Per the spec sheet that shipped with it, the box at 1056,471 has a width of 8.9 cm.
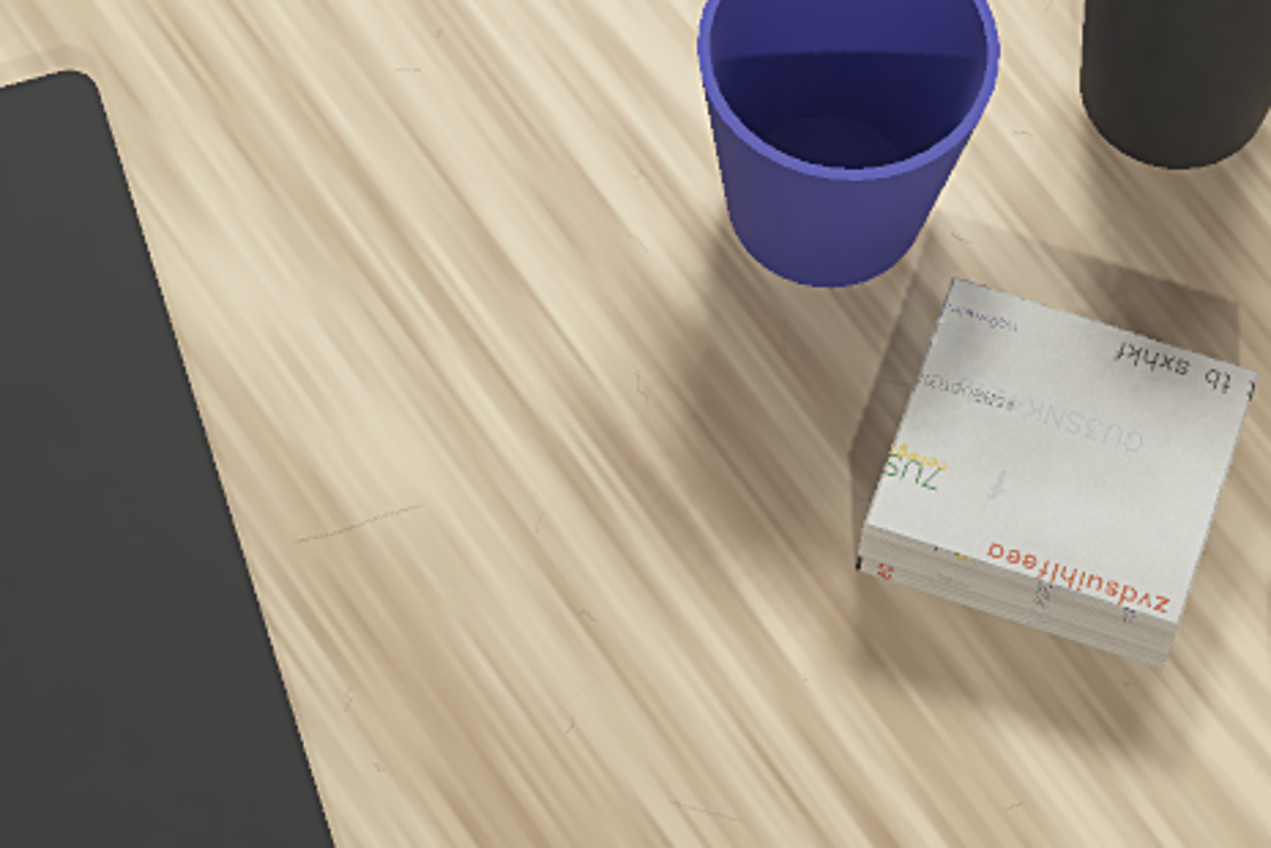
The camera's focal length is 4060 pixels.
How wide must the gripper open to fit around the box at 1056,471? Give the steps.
Physical size = 8.9 cm, as given
There's nothing to calculate: the width is 8.9 cm.
